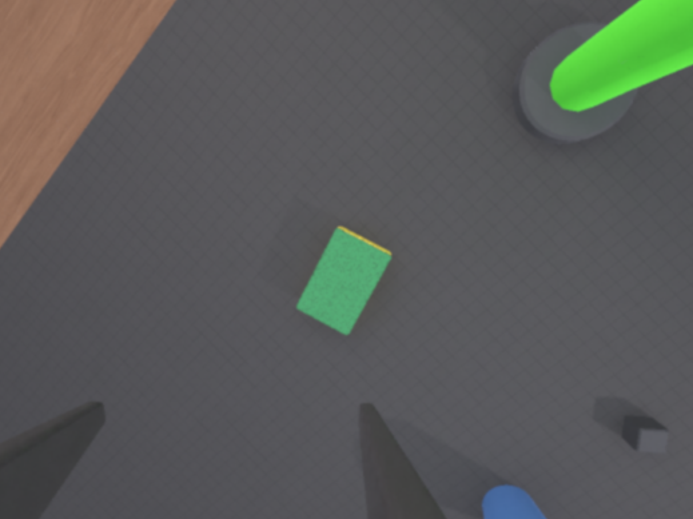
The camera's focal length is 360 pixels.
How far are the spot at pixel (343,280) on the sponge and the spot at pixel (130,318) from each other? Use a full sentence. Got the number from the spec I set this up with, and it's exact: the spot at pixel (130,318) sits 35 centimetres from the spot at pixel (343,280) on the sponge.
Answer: The Euclidean distance from the spot at pixel (343,280) on the sponge to the spot at pixel (130,318) measures 35 centimetres.
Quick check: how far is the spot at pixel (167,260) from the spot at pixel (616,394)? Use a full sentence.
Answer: A string stretched from the spot at pixel (167,260) to the spot at pixel (616,394) would measure 64.7 centimetres.
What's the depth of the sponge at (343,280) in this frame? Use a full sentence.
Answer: Seen from the camera, the sponge at (343,280) lies at a depth of 47.1 centimetres.
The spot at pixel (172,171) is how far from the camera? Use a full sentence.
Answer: The spot at pixel (172,171) is at a depth of 50.9 centimetres.
